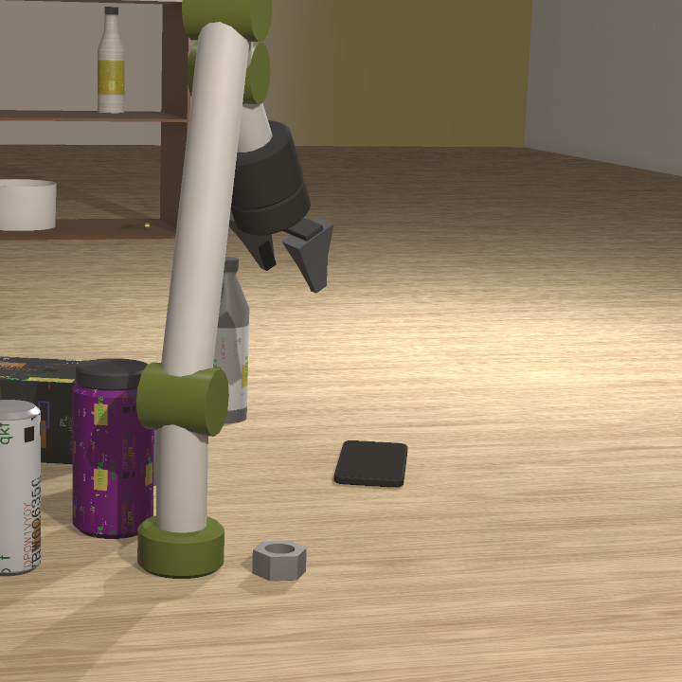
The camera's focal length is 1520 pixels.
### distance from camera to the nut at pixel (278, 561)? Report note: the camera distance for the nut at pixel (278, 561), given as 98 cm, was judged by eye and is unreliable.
121.5 cm.

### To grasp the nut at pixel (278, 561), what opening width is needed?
4.2 cm.

